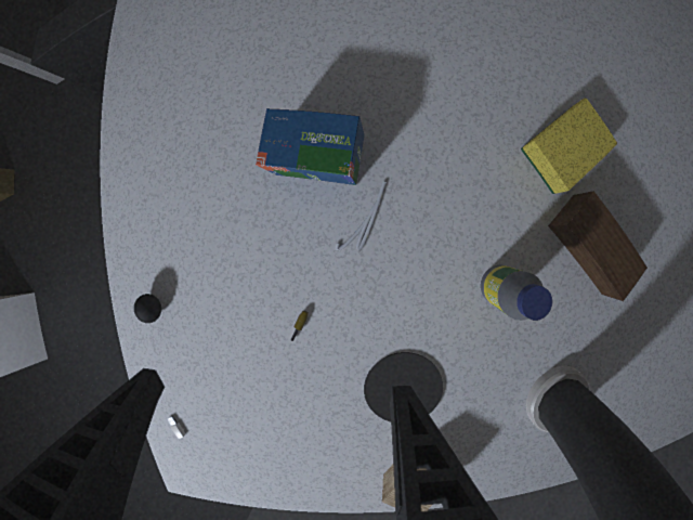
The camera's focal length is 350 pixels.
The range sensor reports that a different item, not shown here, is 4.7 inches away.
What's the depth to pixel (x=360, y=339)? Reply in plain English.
Close to 15.6 inches.

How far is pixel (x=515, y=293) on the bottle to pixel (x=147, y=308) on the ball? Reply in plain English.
I get 16.5 inches.

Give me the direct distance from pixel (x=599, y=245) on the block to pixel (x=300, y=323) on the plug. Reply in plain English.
Around 13.8 inches.

